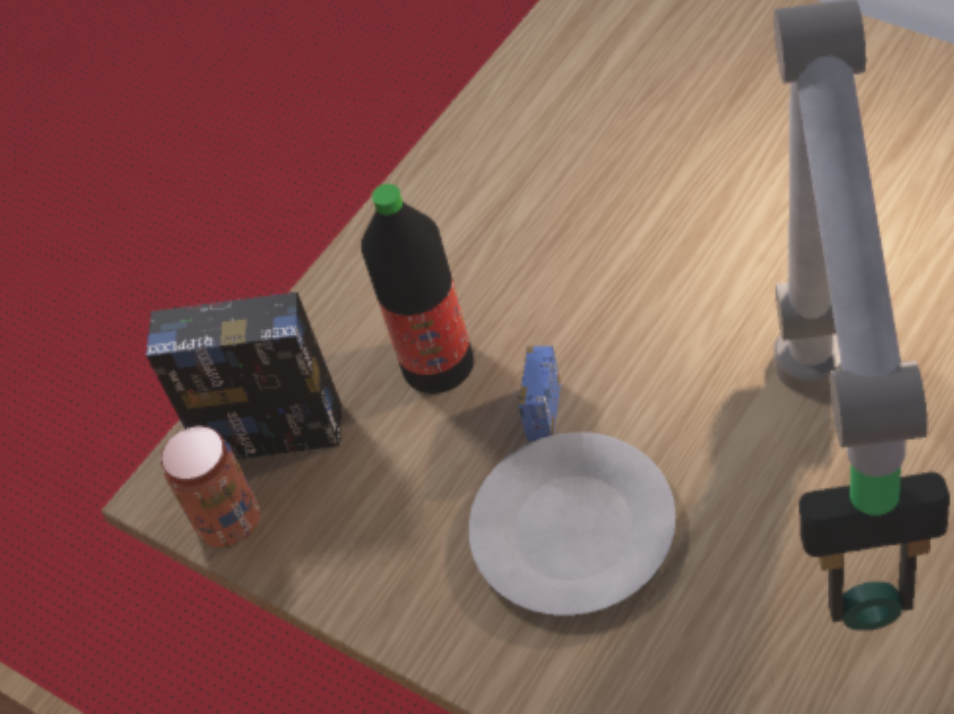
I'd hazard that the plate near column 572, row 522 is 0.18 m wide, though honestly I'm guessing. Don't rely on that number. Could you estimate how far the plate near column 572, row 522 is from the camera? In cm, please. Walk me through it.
True size ≈ 22.6 cm
Edge pixels: (470, 523), (674, 523)
Apparent size = 674 − 470 = 204 px
Focal length ≈ 1710 px
Depth = focal length × true size ÷ apparent size = 1710 × 22.6 ÷ 204 = 189.4 cm
